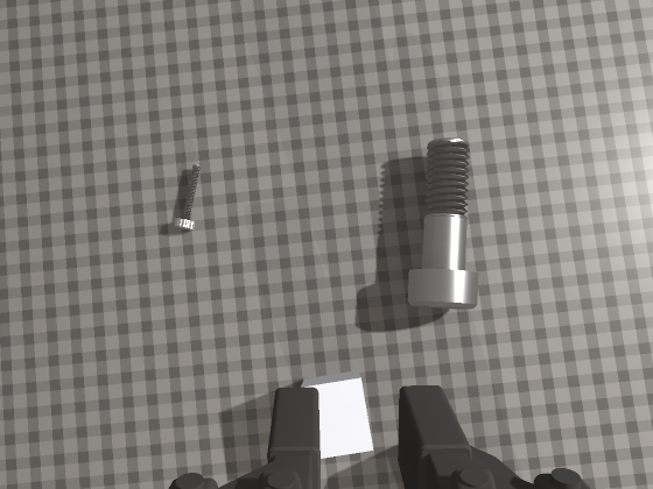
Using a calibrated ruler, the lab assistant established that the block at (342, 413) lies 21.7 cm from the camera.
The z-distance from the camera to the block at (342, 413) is 21.7 cm.
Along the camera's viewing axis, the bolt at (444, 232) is 23.5 cm out.
